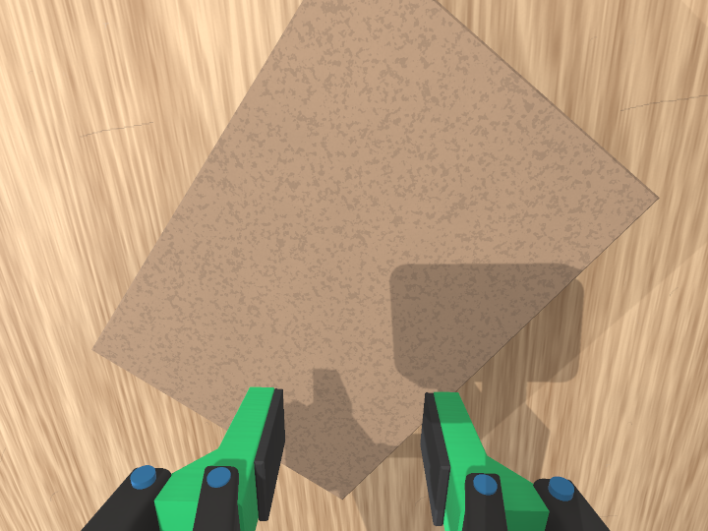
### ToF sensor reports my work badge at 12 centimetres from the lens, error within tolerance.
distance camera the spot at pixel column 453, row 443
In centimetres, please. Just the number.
10.2

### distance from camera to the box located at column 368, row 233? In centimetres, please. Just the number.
15.9

